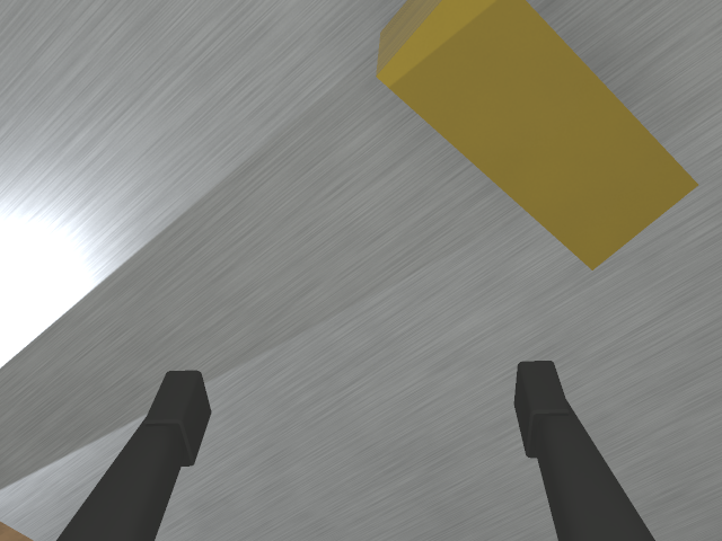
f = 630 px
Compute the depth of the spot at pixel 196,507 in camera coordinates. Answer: Roughly 16.3 inches.
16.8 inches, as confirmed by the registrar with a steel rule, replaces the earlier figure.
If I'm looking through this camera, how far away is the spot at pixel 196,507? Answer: 16.8 inches.
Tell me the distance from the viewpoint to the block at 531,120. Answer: Roughly 8 inches.
